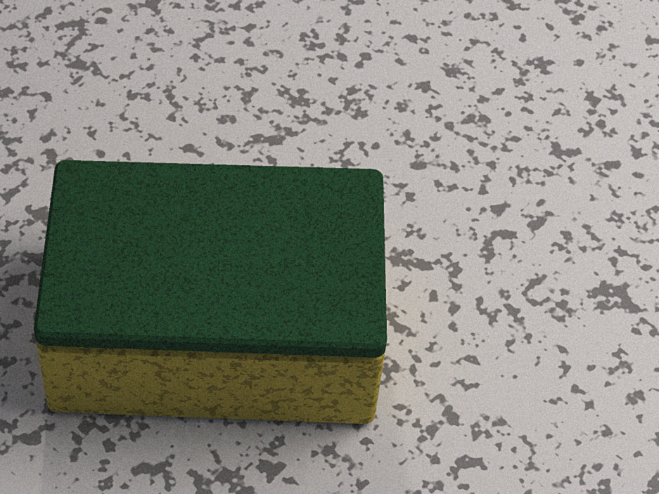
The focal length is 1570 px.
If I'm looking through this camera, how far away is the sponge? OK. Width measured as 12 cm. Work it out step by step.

Real size = 12.0 cm (given)
Opposite edges: (39, 284), (385, 297)
Apparent size = √((385 − 39)² + (297 − 284)²) = 346 px
Depth = focal length × real size ÷ apparent size = 1570 × 12.0 ÷ 346 = 54.5 cm
